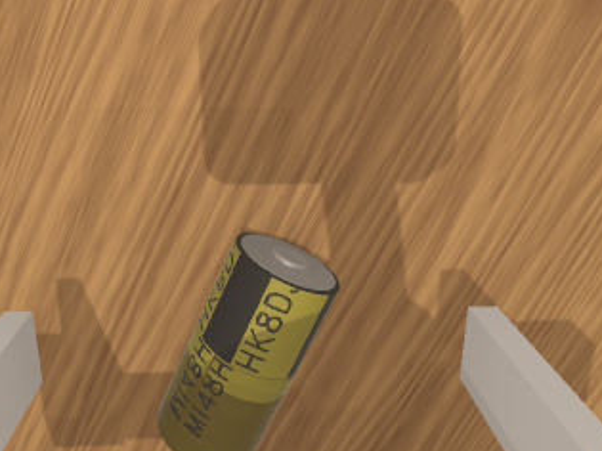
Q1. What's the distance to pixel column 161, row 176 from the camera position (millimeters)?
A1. 123

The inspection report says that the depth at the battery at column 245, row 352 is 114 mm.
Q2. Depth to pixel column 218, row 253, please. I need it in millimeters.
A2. 133

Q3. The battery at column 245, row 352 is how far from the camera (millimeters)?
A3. 114

